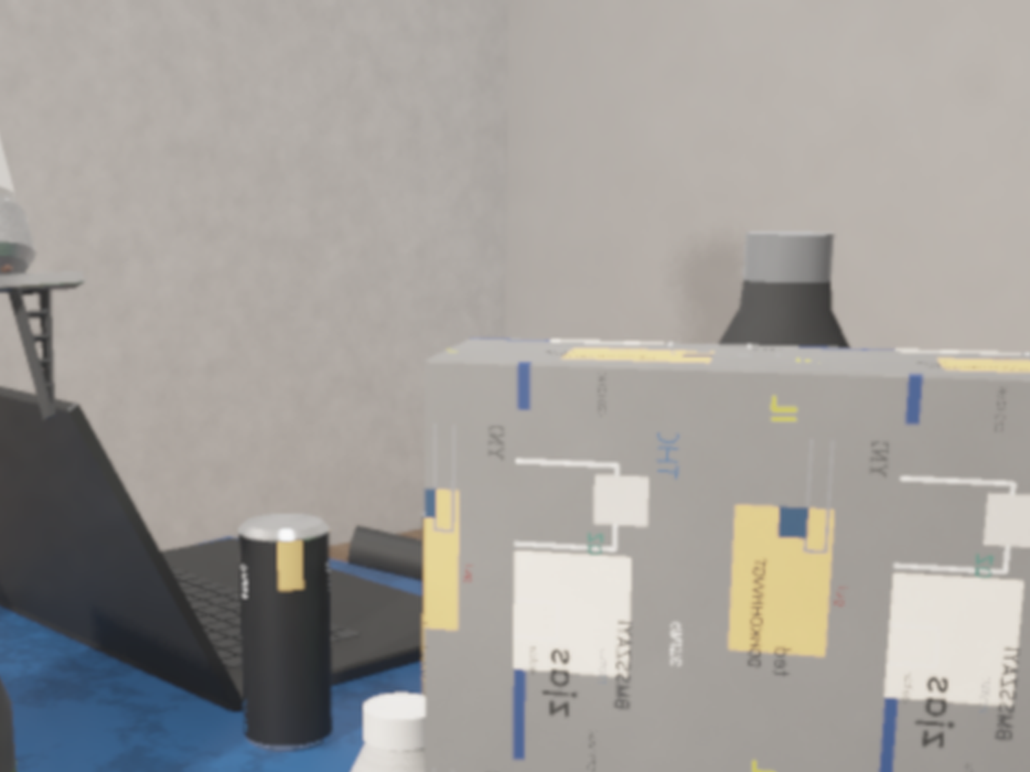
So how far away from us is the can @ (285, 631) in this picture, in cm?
85
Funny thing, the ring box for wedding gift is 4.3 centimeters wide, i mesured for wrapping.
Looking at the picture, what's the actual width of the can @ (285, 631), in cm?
5
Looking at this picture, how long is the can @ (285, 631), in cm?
14
